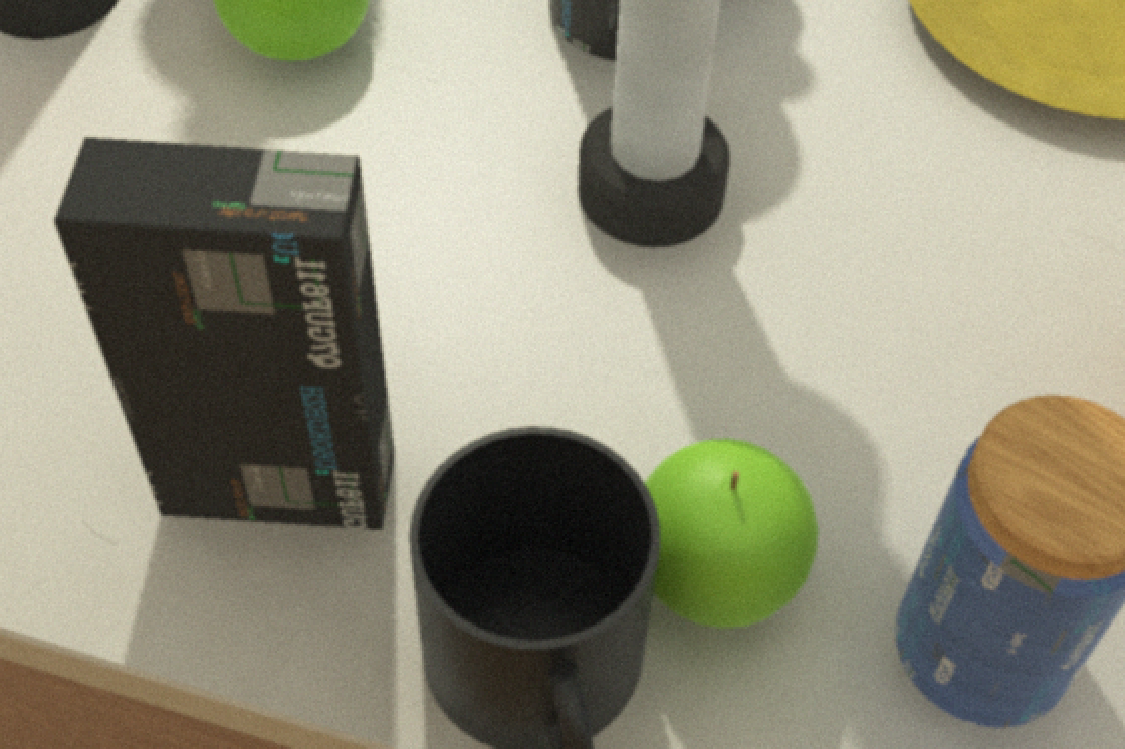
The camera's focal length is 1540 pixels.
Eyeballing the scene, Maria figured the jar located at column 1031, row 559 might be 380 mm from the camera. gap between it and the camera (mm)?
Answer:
499 mm
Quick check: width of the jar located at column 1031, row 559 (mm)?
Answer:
66 mm
